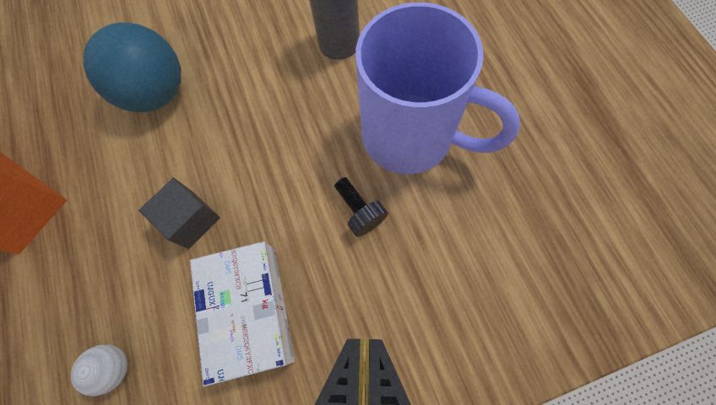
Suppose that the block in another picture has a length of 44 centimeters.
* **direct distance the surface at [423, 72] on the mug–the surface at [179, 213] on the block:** 20.3 centimeters.
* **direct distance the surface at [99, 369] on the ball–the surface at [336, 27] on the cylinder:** 28.8 centimeters.
